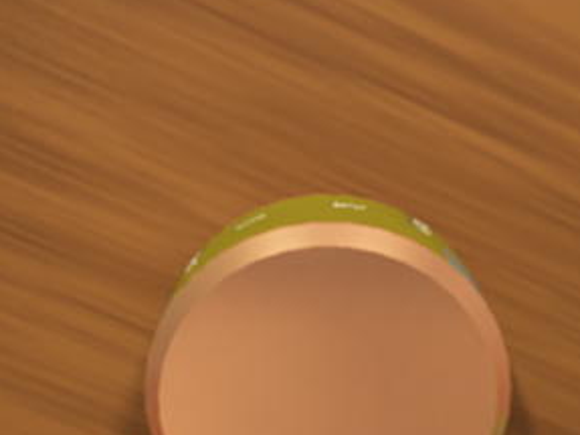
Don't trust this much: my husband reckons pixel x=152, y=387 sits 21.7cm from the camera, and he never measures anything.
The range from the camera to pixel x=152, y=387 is 19.2cm.
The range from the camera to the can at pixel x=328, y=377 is 18.9cm.
